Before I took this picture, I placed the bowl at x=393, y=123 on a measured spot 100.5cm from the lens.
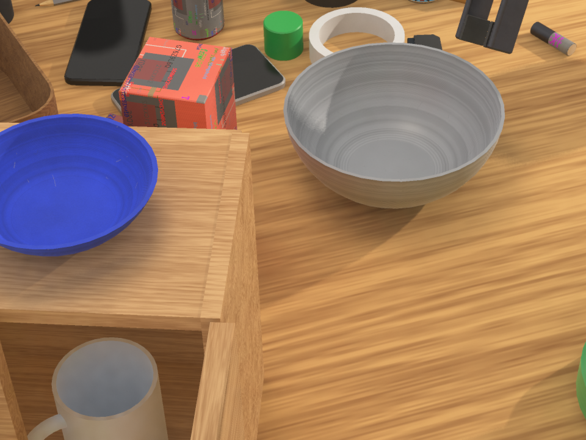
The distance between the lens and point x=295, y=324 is 86.5cm.
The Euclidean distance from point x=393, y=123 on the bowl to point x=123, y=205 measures 40.8cm.
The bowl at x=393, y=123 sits 100.5cm from the camera.
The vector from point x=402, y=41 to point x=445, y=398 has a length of 36.5cm.
